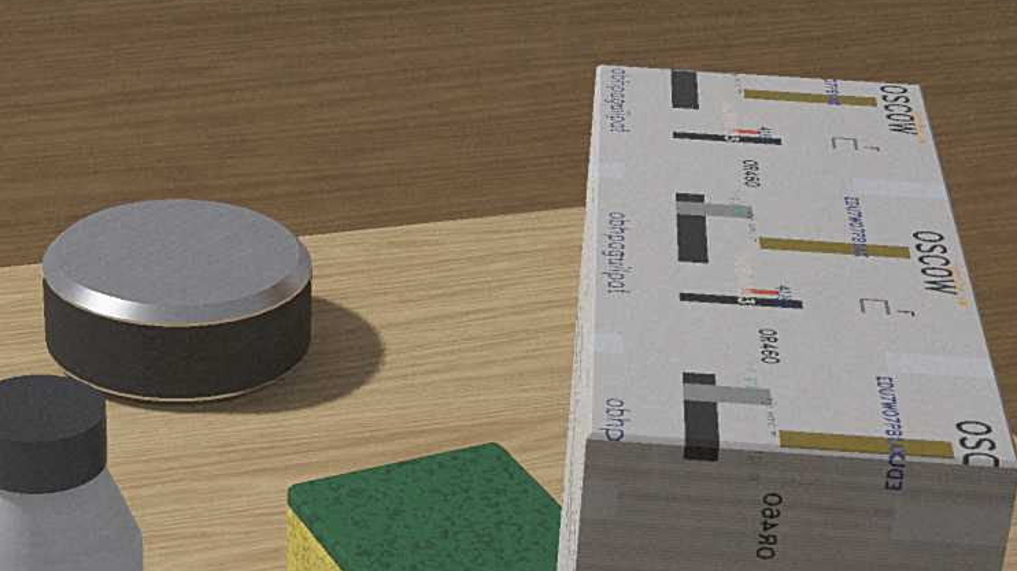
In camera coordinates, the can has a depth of 76.6 cm.
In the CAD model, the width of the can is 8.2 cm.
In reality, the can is 8.2 cm wide.
